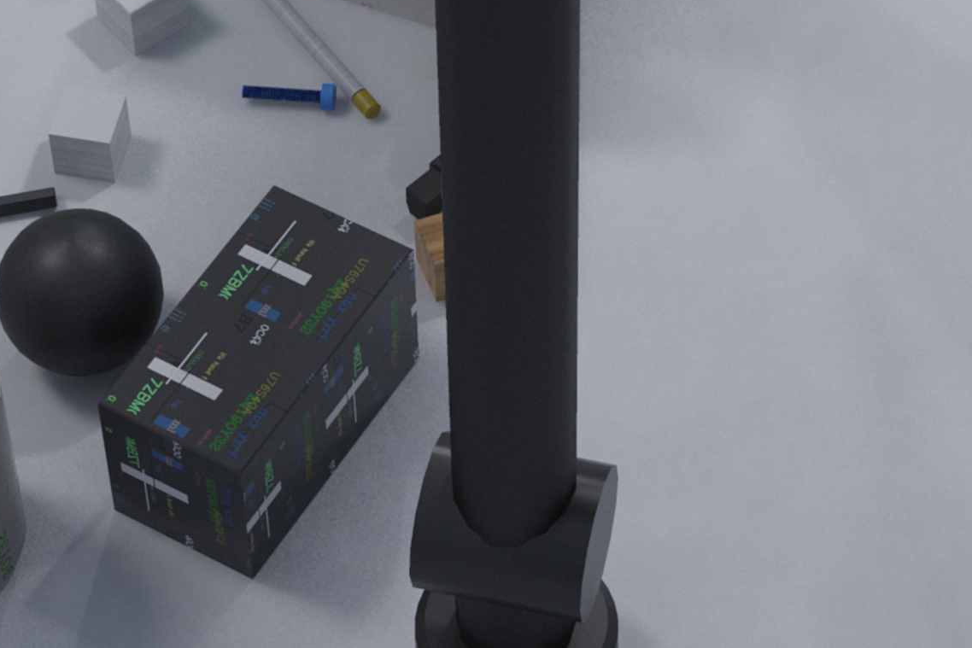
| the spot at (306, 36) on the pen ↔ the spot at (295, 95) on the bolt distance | 0.03m |
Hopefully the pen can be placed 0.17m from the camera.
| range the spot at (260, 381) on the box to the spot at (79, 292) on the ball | 0.09m |
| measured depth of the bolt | 1.67m |
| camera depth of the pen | 1.69m |
